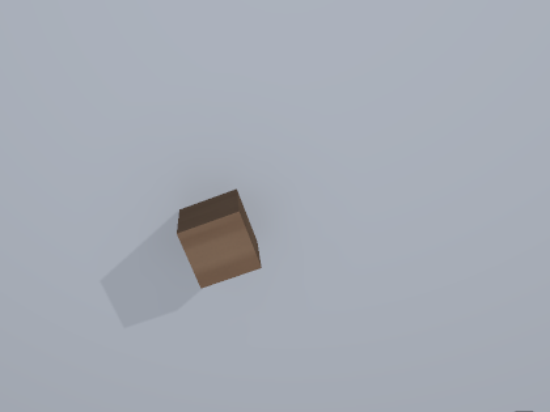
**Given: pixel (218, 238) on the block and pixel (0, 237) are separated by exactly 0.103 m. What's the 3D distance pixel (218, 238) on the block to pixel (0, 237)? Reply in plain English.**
Straight line: 0.103 m.

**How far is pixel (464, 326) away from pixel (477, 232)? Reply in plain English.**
0.05 m

